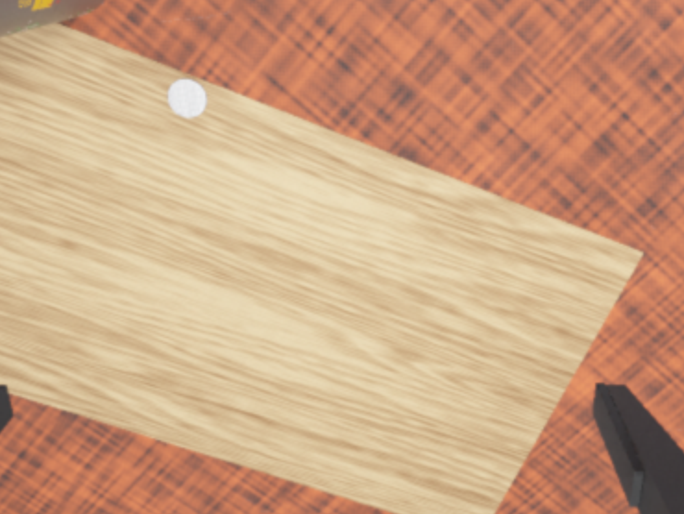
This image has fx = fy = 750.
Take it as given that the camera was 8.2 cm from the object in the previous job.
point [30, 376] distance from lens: 49.4 cm
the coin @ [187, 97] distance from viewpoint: 41.2 cm
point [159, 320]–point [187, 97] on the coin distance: 14 cm
